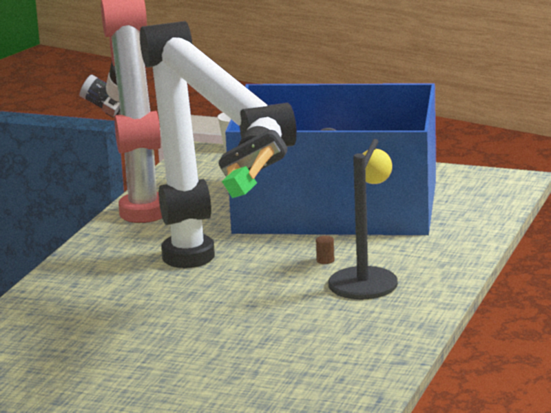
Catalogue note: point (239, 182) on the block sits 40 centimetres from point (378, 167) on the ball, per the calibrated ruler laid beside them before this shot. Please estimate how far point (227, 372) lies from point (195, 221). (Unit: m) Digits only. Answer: 0.42
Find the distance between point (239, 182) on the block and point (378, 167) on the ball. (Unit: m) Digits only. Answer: 0.4
